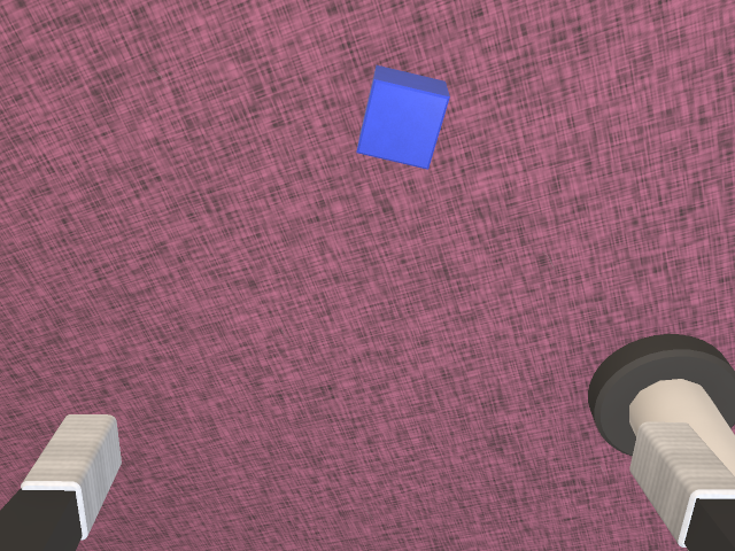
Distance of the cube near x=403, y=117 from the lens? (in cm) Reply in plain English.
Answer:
Roughly 32.8 cm.
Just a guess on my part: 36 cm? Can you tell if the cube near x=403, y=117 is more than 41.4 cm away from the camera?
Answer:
No.
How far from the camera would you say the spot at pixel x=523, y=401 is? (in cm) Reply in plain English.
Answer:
Its depth is about 45.6 cm.
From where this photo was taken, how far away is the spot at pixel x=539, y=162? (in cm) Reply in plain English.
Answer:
37.6 cm from the camera.
